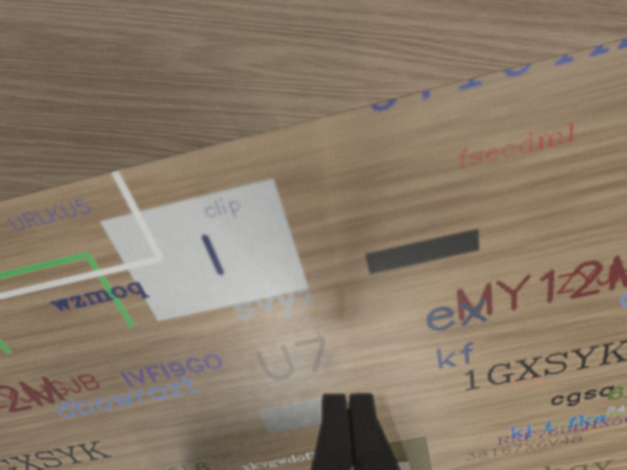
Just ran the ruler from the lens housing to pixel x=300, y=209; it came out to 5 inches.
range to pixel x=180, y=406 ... 7 inches
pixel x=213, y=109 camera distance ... 50 inches
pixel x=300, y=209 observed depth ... 5 inches
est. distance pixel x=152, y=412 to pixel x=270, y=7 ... 48 inches
